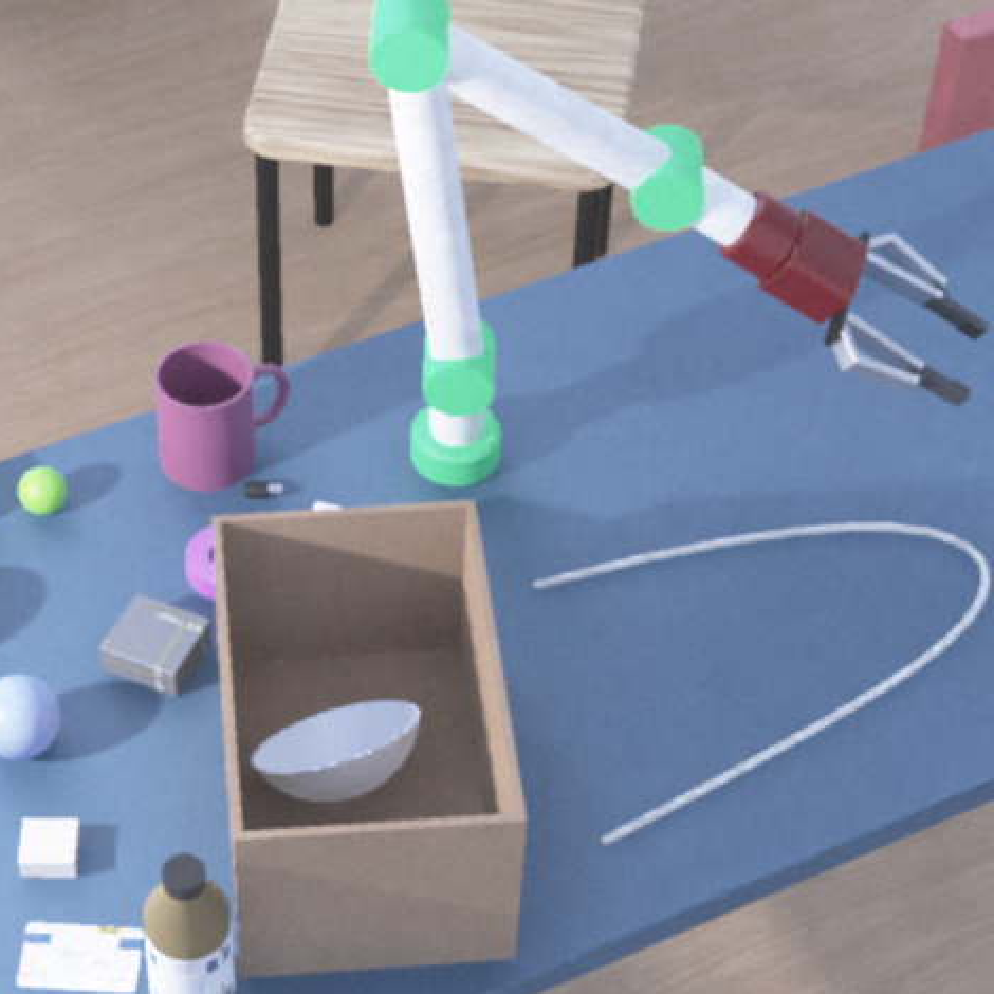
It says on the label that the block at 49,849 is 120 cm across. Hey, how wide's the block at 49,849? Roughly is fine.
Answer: That 120 cm doesn't fit this picture. I'd estimate 4 cm.
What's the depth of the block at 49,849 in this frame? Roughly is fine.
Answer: Approx. 193 cm.
